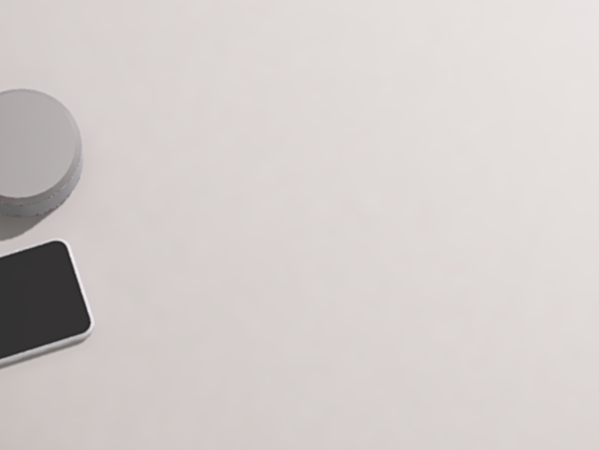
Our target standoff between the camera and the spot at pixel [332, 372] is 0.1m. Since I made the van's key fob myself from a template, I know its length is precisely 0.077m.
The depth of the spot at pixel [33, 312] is 1.6m.
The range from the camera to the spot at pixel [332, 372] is 1.6m.
